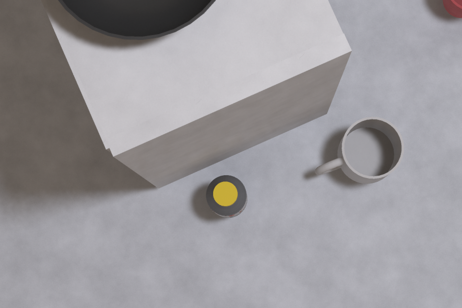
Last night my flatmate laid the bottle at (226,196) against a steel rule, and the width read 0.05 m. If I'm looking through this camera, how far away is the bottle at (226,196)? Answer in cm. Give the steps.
Real size = 5.0 cm (your figure)
Edges: (211, 181), (242, 211)
Apparent size = √((242 − 211)² + (211 − 181)²) = 43 px
Focal length ≈ 1270 px
Depth = focal length × real size ÷ apparent size = 1270 × 5.0 ÷ 43 = 147.7 cm
